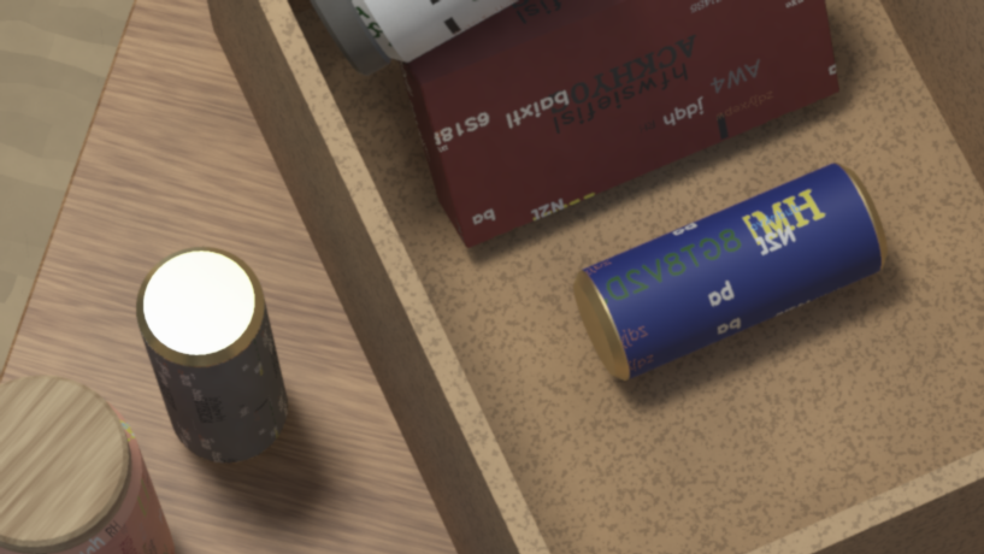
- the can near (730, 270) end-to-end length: 0.14 m
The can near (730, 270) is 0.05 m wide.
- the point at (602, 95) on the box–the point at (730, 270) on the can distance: 0.09 m
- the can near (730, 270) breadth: 0.05 m
